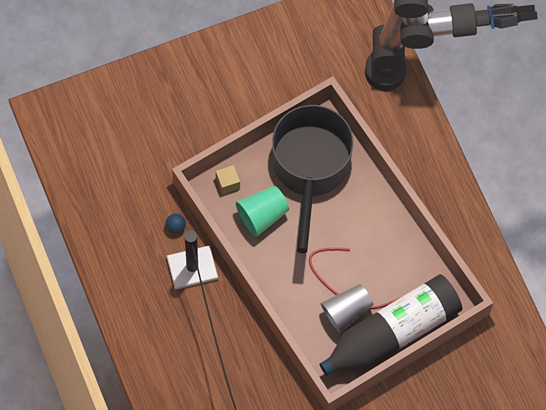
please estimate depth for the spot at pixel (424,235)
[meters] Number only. 4.95
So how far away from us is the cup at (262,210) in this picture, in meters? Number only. 4.88
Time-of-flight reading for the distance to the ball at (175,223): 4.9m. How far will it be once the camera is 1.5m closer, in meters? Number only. 3.4
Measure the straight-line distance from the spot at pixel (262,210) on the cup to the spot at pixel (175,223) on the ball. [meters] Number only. 0.18
